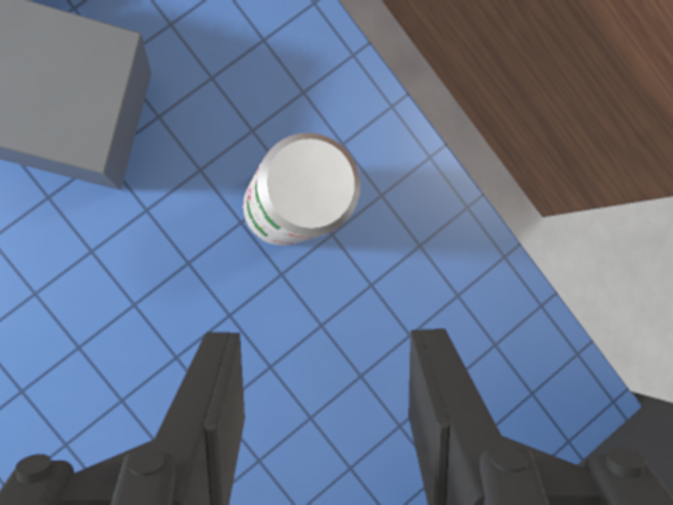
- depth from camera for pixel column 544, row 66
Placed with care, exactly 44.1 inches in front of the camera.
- 44.1 inches.
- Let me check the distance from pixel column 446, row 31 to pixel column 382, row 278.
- 33.6 inches.
